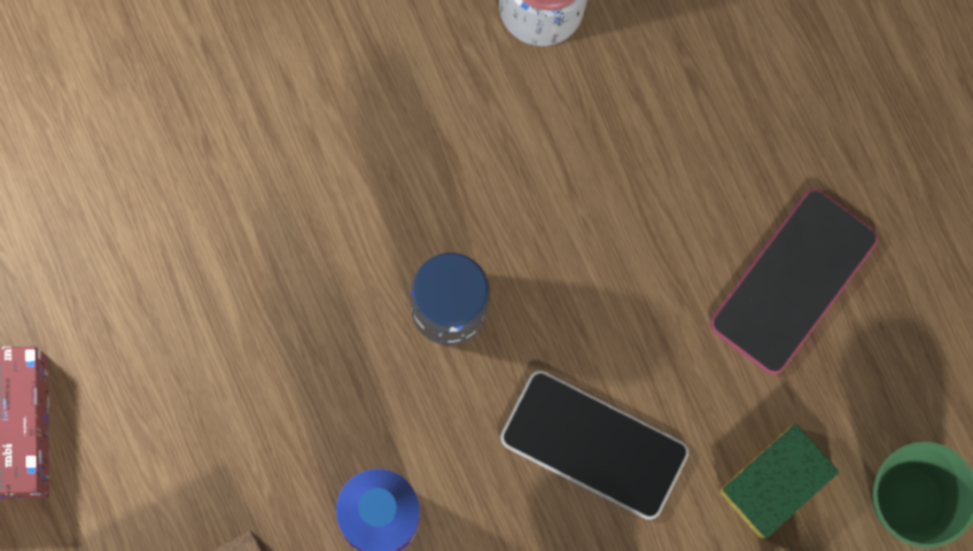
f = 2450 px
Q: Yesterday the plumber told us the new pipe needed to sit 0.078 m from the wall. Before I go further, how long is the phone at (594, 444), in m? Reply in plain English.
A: 0.15 metres.
